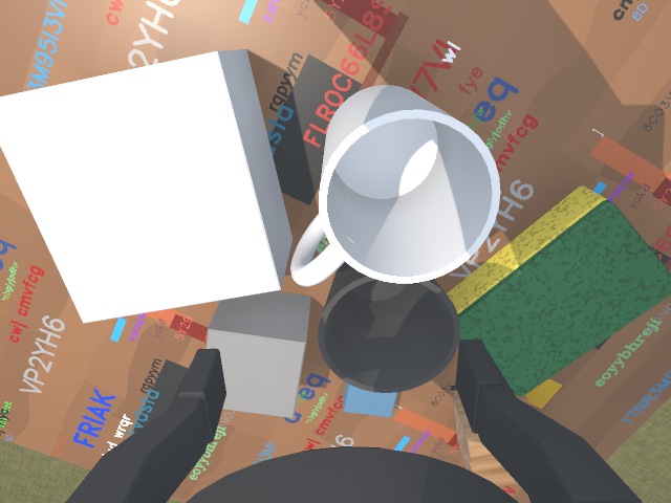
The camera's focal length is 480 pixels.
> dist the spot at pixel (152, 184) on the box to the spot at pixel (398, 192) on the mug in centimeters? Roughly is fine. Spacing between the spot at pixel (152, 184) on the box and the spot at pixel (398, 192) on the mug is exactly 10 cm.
10 cm
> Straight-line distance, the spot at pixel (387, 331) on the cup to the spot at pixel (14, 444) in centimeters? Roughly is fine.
about 111 cm
